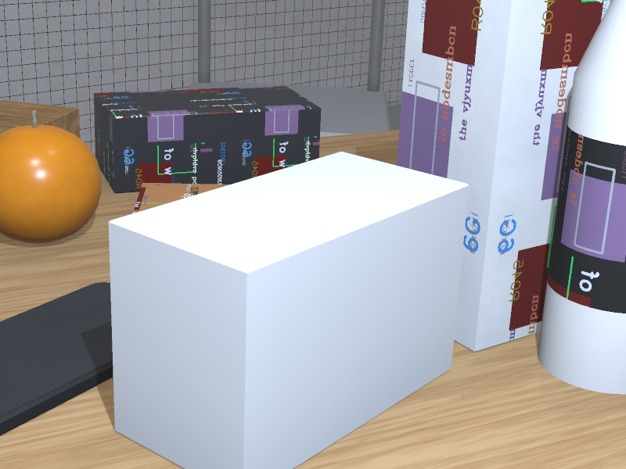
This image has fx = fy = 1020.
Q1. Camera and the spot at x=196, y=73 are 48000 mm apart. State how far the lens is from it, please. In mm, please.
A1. 48000 mm can't be right. It looks like about 3480 mm.

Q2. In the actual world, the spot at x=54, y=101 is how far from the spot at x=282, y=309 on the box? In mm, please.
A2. approx. 2925 mm

